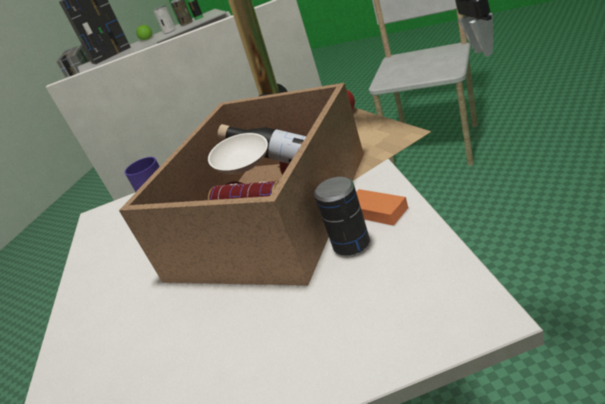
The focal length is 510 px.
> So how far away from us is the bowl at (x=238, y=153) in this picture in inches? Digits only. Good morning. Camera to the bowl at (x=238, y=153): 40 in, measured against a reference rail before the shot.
40
